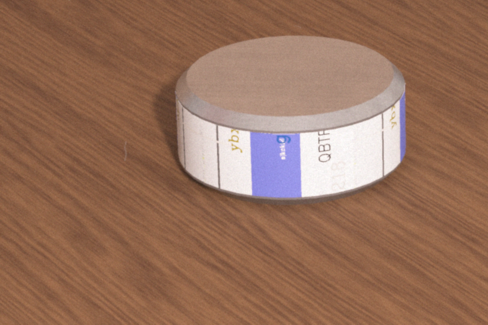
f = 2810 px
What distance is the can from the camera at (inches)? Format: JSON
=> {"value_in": 39.5}
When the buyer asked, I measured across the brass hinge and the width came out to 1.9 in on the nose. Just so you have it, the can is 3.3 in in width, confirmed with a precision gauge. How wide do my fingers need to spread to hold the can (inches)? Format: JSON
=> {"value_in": 3.3}
